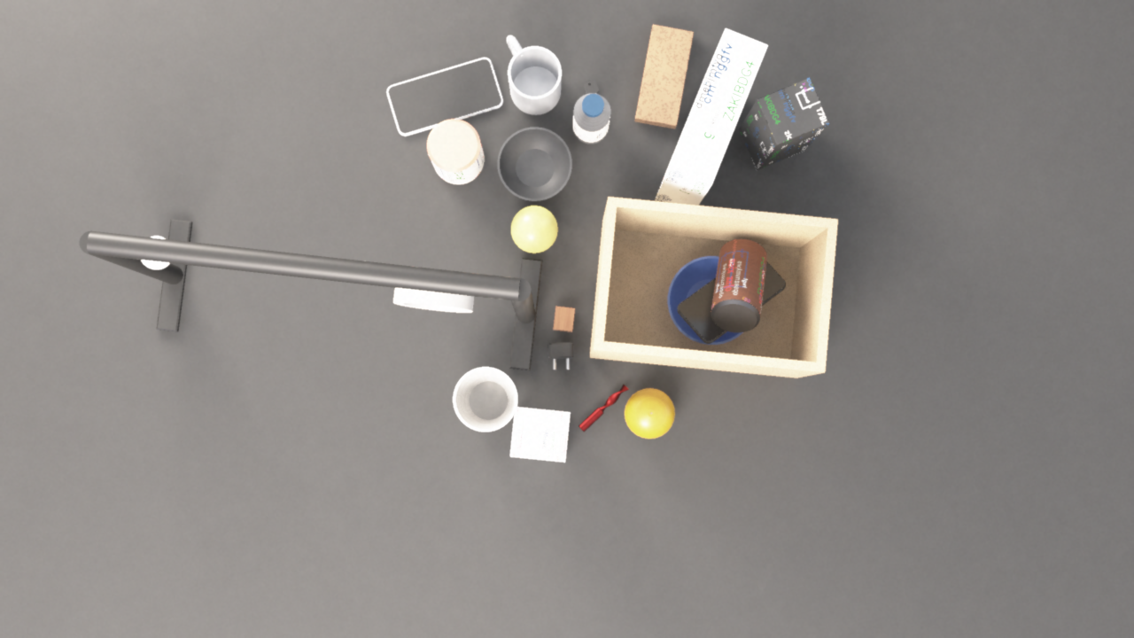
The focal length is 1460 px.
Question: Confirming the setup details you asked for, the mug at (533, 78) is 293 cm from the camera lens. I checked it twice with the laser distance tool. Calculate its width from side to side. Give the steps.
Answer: Depth: about 293.0 cm (from the question)
Endpoints: (509, 75), (561, 74)
Size in pixels = sqrt((561 - 509)^2 + (75 - 74)^2) = 52 px
True size = depth * size in pixels / focal length = 293.0 * 52 / 1460 = 10.4 cm
